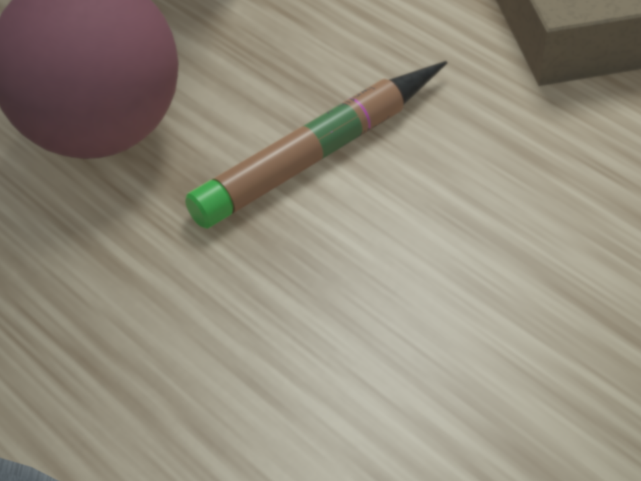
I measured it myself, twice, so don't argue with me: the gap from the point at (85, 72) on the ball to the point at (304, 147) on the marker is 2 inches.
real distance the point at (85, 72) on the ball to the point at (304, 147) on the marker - 2 inches
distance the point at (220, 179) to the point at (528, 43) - 3.4 inches
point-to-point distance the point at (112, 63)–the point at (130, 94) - 0.3 inches
